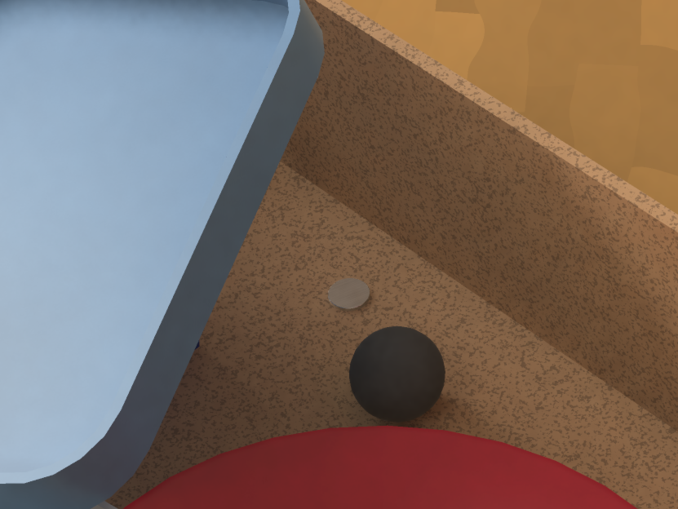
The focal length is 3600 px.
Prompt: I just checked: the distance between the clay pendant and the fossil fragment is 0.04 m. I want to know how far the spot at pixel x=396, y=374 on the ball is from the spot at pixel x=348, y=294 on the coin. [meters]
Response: Around 0.09 m.

